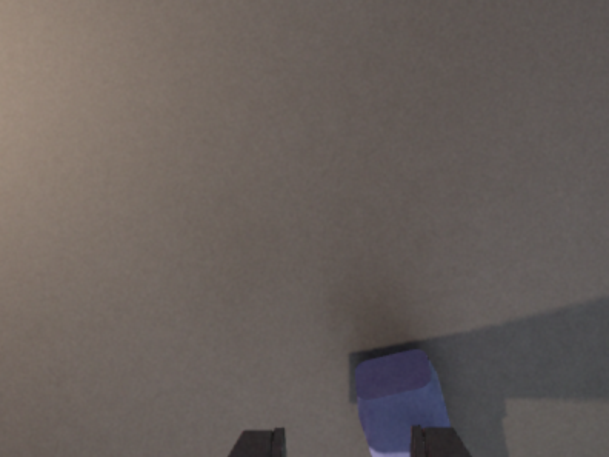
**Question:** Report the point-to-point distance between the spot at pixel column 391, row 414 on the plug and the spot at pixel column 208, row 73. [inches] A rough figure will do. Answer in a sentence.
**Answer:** As the crow flies, the spot at pixel column 391, row 414 on the plug to the spot at pixel column 208, row 73 is 3 in.

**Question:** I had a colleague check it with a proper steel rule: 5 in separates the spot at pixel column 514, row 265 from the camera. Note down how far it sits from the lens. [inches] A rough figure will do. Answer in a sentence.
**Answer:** The spot at pixel column 514, row 265 is at a depth of 5 in.

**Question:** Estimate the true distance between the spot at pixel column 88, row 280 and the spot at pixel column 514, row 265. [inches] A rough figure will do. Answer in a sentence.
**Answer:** Between the spot at pixel column 88, row 280 and the spot at pixel column 514, row 265, the distance is 4 in.

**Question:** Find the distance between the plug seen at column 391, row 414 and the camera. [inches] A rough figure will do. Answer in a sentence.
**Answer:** The plug seen at column 391, row 414 has a depth from the camera of 5 in.

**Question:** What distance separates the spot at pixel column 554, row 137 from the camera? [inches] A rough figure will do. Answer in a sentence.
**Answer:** In camera coordinates, the spot at pixel column 554, row 137 has a depth of 4 in.

